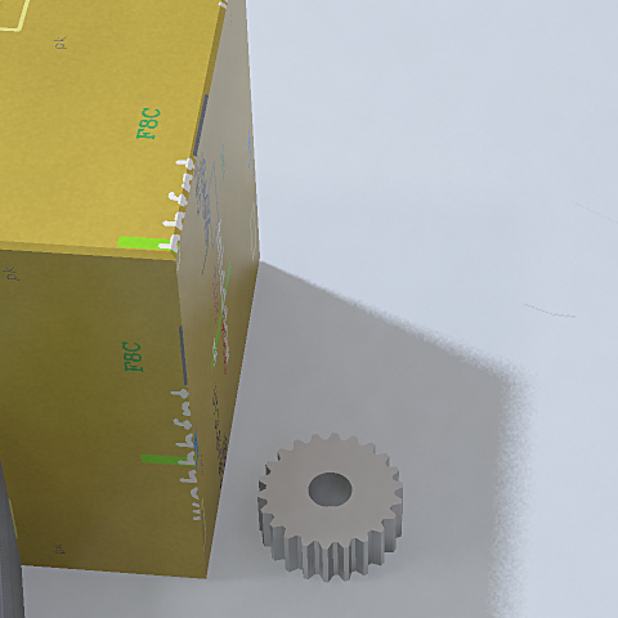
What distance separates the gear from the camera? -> 353mm
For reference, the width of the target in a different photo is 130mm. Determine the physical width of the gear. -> 22mm
